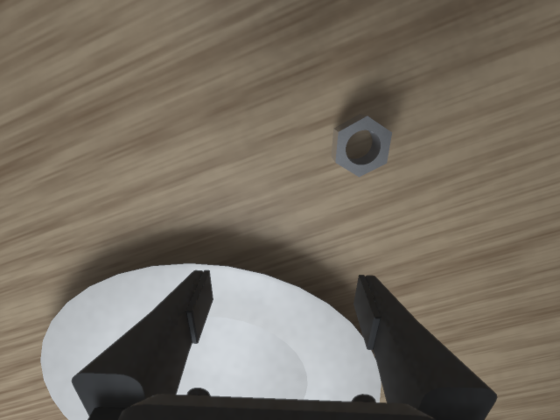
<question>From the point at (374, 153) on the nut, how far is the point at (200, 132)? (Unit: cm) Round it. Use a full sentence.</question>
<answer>The distance from the point at (374, 153) on the nut to the point at (200, 132) is 9 cm.</answer>
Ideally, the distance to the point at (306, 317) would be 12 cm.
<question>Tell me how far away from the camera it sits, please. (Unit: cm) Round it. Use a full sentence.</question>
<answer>The distance from the camera to the point at (306, 317) is 18 cm.</answer>
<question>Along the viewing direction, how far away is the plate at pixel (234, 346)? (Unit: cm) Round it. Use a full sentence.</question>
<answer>The z-distance from the camera to the plate at pixel (234, 346) is 20 cm.</answer>
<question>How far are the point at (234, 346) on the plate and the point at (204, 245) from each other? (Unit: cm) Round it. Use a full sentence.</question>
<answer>A string stretched from the point at (234, 346) on the plate to the point at (204, 245) would measure 9 cm.</answer>
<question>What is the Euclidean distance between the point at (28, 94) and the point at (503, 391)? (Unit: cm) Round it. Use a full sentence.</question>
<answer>The direct distance between the point at (28, 94) and the point at (503, 391) works out to 39 cm.</answer>
